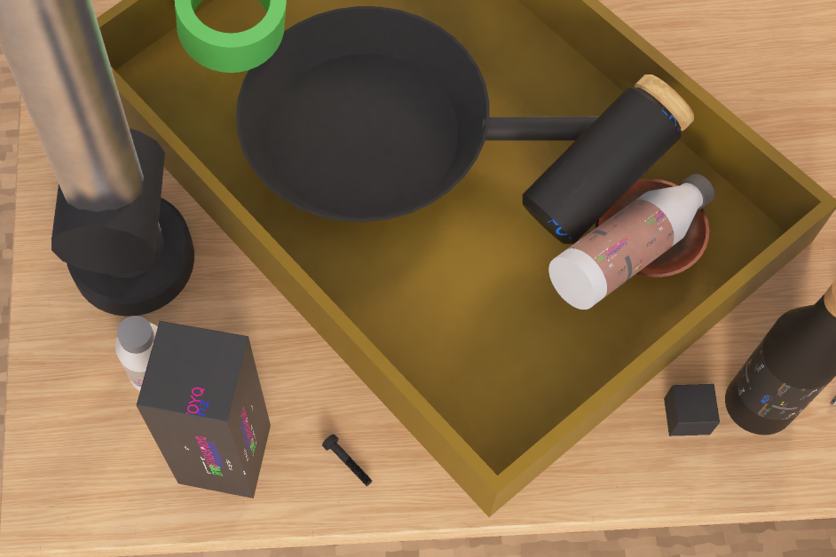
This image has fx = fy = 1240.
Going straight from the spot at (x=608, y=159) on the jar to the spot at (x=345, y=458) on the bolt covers 34.3 cm.
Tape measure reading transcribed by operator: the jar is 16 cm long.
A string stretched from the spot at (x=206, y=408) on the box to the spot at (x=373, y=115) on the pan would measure 45.3 cm.
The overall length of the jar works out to 16 cm.
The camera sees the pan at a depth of 124 cm.
